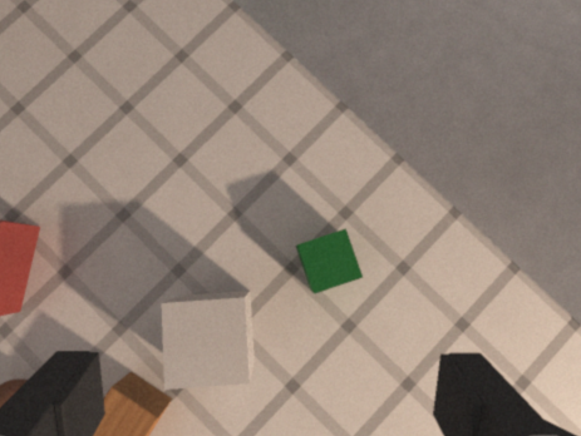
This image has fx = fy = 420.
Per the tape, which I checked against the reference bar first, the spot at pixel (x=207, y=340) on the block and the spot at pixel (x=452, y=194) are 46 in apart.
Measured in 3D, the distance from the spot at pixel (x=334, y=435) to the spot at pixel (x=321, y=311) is 3 in.
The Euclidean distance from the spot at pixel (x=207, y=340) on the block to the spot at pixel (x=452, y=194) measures 46 in.
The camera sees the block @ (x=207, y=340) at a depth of 9 in.
